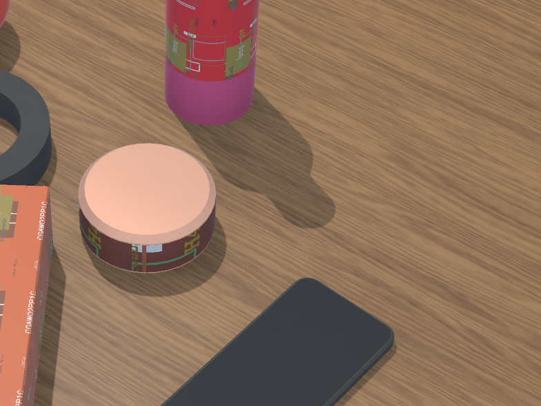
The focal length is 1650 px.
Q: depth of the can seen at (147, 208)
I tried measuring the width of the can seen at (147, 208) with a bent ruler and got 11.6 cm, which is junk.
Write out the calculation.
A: True size: about 8.3 cm
Edges: (79, 208), (215, 208)
Apparent size = 215 - 79 = 136 px
Depth = focal length * true size / apparent size = 1650 * 8.3 / 136 = 100.7 cm
